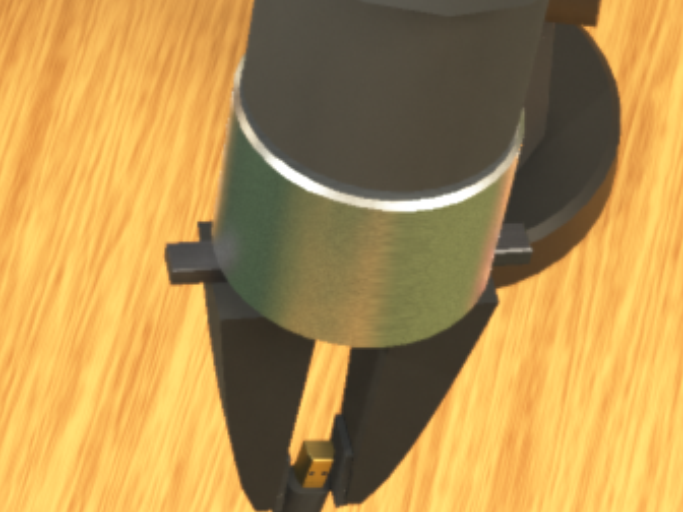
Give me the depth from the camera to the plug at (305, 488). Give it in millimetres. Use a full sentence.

The camera depth at the plug at (305, 488) is 869 mm.

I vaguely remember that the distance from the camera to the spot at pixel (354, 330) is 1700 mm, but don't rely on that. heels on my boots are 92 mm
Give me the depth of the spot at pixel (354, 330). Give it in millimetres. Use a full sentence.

The spot at pixel (354, 330) is at a depth of 775 mm.

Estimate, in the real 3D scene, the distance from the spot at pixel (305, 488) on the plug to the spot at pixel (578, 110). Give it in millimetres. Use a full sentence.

A string stretched from the spot at pixel (305, 488) on the plug to the spot at pixel (578, 110) would measure 474 mm.

